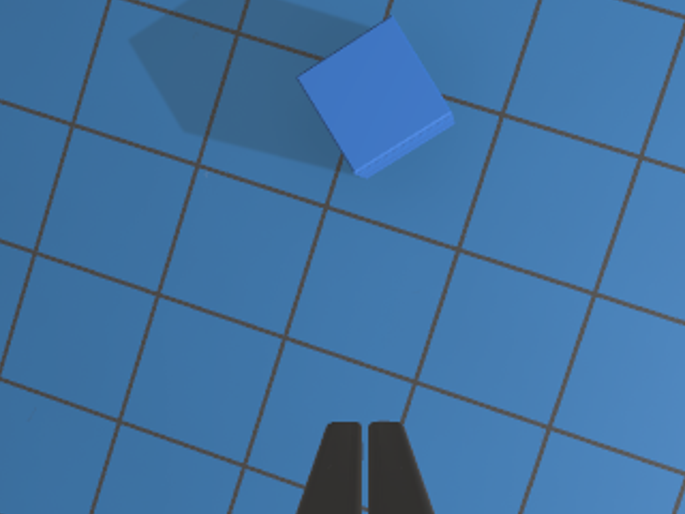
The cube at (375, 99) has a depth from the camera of 33.9 centimetres.
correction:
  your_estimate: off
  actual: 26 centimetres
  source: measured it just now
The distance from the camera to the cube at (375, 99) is 26 centimetres.
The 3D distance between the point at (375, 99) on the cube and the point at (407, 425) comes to 10.2 centimetres.
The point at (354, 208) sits 29.4 centimetres from the camera.
